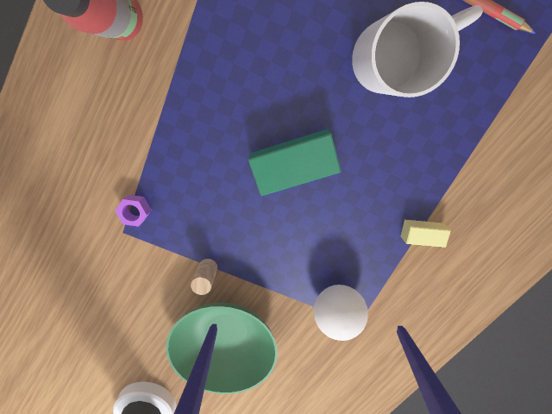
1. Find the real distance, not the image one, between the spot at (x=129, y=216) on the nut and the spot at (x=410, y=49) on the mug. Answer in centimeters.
36.4 centimeters
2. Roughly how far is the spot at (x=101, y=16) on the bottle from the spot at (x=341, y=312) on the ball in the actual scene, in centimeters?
37.3 centimeters
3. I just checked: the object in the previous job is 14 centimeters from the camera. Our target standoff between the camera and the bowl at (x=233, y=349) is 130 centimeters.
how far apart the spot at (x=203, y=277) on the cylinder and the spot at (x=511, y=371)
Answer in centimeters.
193.2 centimeters
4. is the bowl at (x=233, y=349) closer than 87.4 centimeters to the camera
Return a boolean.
true
